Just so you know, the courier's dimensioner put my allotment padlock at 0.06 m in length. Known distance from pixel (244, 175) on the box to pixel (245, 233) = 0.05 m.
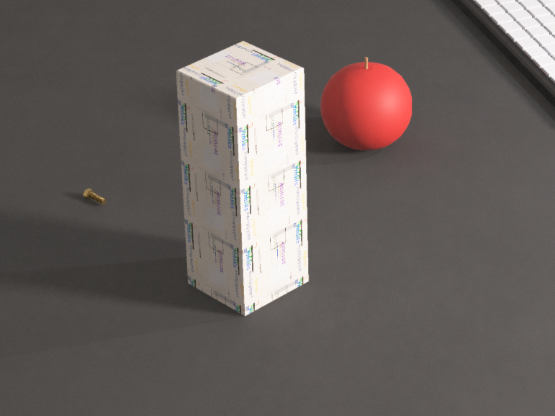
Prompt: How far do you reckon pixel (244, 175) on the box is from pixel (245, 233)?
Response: 0.05 m

